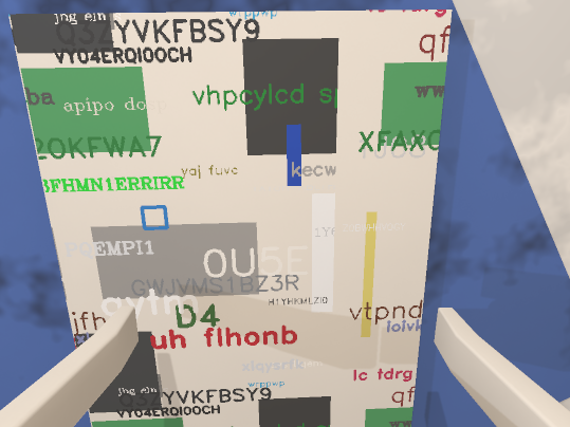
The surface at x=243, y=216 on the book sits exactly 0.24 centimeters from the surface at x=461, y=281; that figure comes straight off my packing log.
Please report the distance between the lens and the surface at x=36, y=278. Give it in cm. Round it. 18 centimeters
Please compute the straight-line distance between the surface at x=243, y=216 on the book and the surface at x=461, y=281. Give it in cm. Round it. 0.24 centimeters can't be right. It looks like about 11 centimeters.
